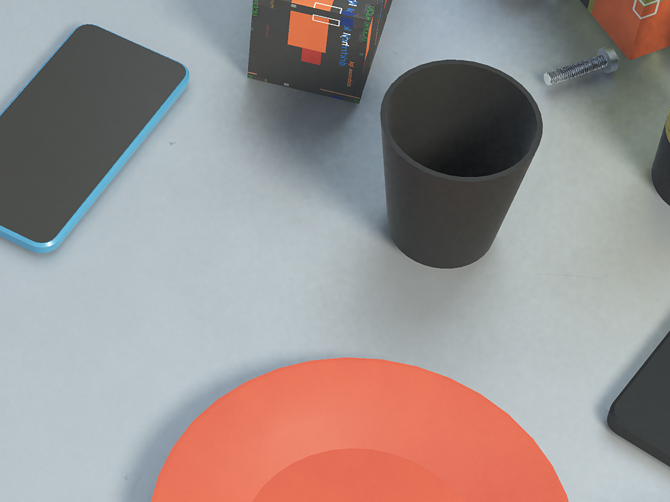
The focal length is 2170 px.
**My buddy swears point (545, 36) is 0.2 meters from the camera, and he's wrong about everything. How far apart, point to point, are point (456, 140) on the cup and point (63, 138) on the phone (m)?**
0.217 meters

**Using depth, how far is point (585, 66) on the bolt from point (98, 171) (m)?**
0.294 meters

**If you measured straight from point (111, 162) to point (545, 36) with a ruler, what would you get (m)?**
0.279 meters

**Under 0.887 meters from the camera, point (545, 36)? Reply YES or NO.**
NO

